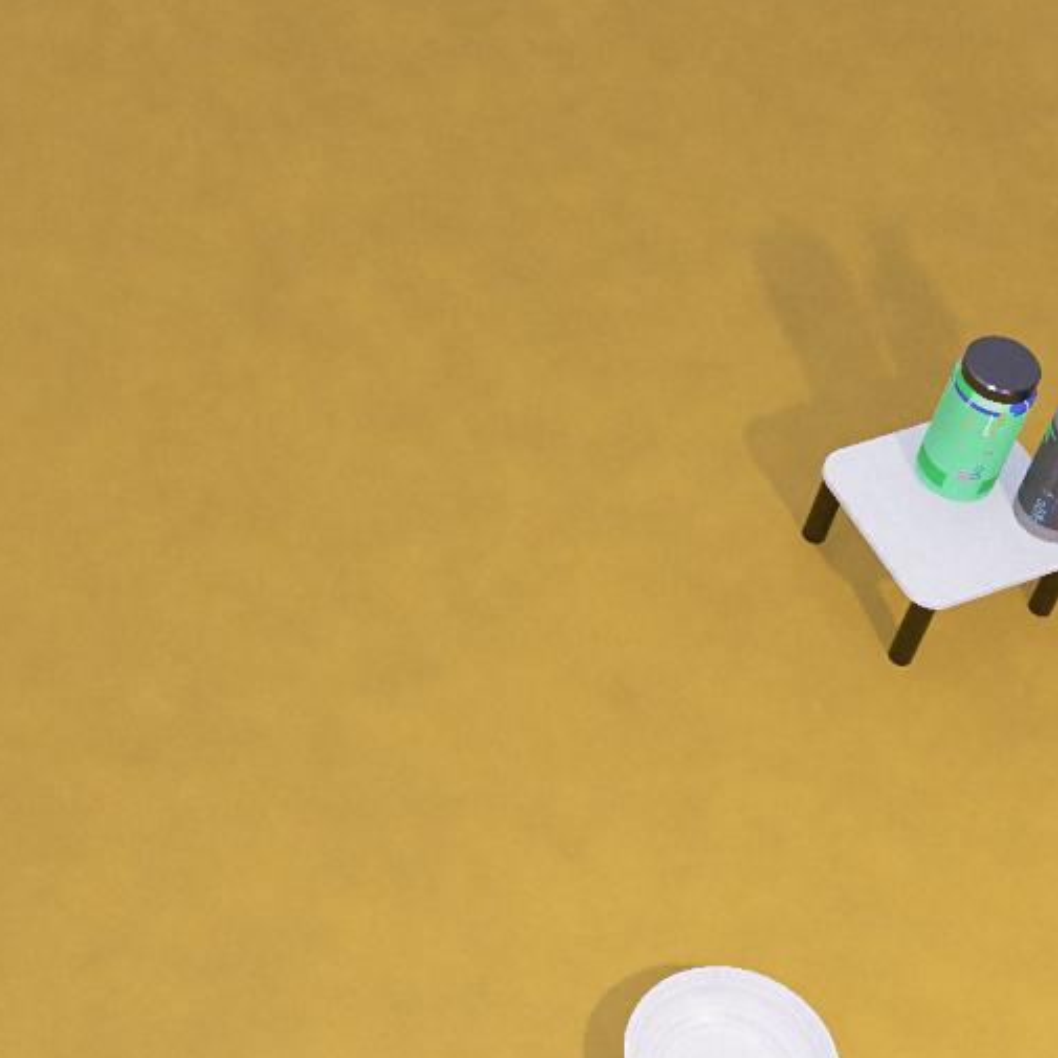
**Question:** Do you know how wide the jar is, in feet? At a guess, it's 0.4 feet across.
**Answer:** around 0.2 feet

